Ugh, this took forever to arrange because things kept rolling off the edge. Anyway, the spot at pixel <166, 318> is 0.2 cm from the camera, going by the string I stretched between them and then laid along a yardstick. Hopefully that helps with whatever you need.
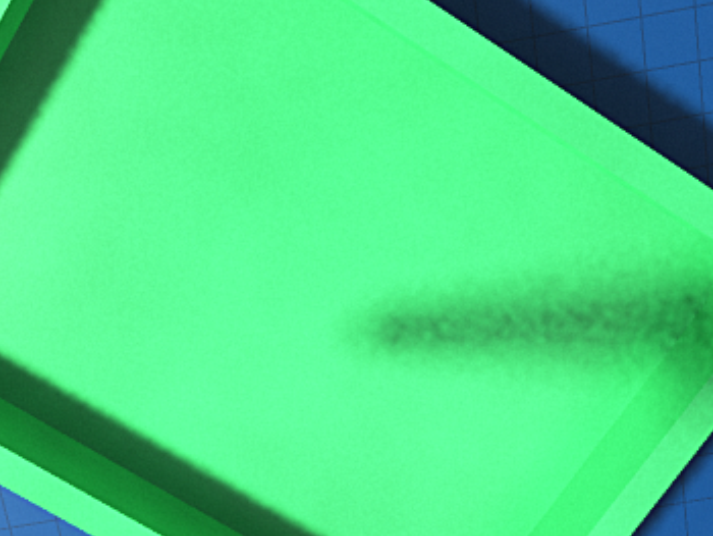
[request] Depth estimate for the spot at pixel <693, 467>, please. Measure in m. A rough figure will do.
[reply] Approximately 0.22 m.
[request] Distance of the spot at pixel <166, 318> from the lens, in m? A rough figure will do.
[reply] About 0.2 m, going by the photo. Is 0.2 cm a typo?
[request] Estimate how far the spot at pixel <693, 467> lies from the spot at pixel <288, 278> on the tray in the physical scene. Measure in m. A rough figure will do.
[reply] My estimate is 0.09 m.
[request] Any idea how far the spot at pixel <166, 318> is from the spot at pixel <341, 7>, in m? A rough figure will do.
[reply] ~0.07 m
